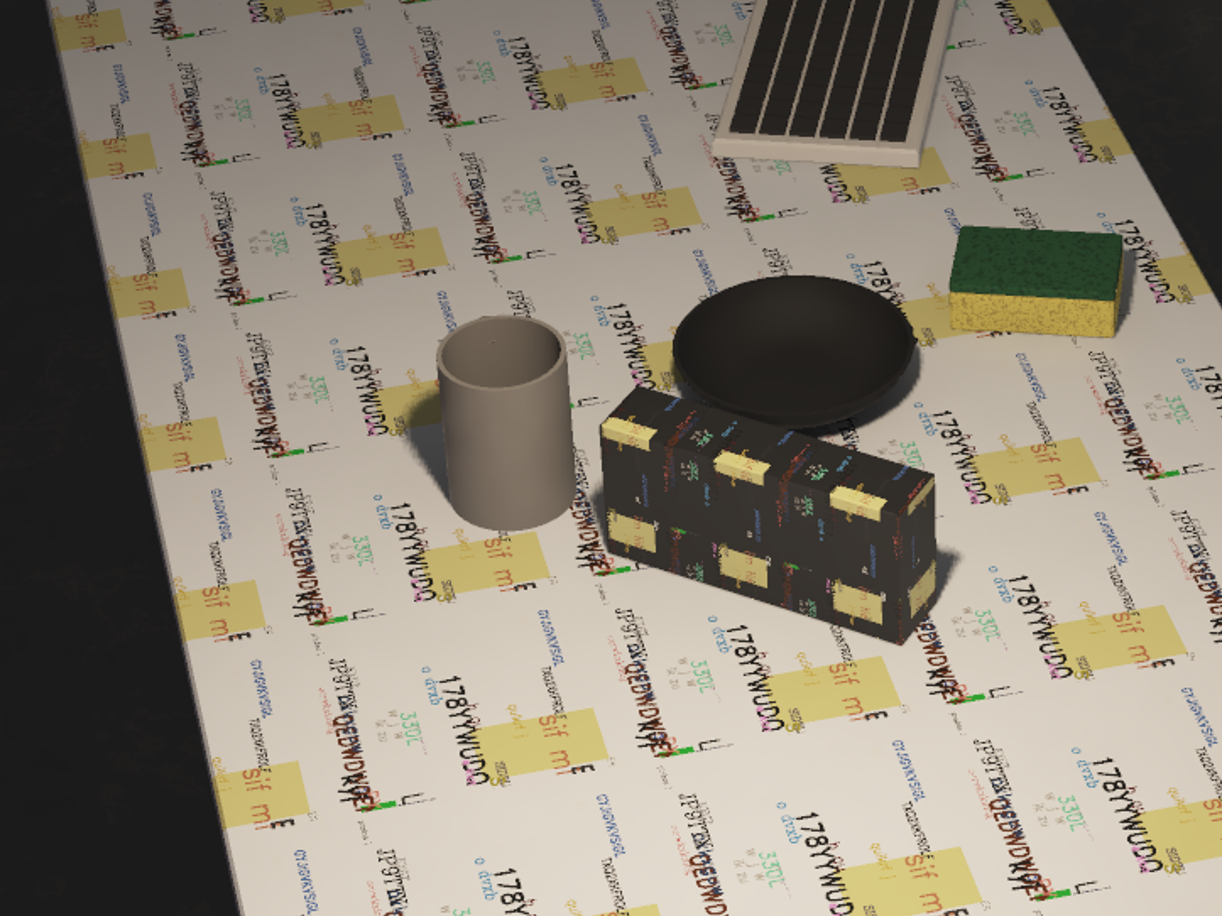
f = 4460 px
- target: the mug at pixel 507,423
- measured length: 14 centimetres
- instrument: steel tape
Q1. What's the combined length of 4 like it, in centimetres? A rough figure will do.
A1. That comes to 56 centimetres.

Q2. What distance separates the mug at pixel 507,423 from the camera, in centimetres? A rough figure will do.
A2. 288 centimetres from the camera.

